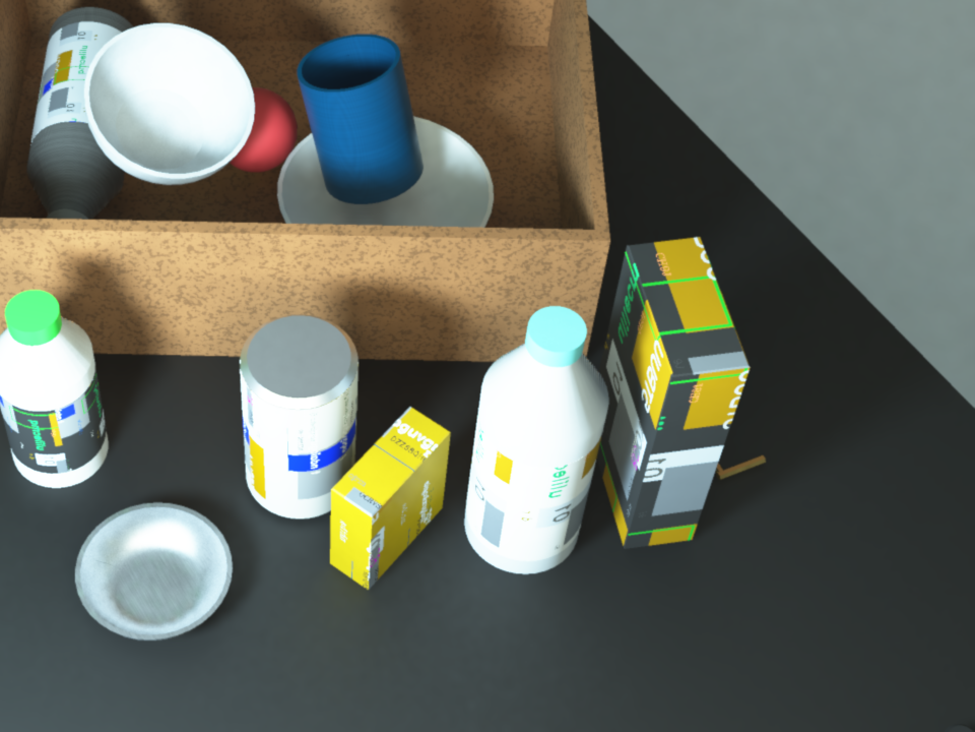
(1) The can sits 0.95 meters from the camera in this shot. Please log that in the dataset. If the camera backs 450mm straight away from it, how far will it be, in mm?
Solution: 1400
